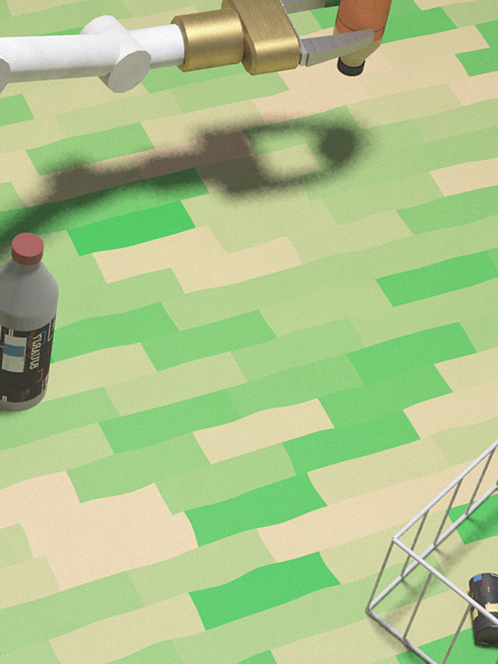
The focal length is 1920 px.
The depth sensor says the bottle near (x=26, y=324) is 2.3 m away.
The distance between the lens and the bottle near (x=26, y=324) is 2.3 m.
